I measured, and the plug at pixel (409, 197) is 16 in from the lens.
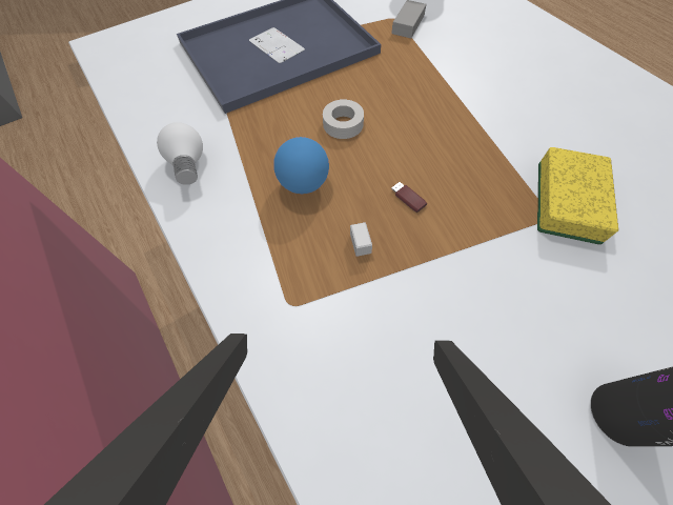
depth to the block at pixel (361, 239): 14.5 in
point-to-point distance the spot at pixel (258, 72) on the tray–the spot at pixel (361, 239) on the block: 12.7 in
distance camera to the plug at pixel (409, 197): 16 in
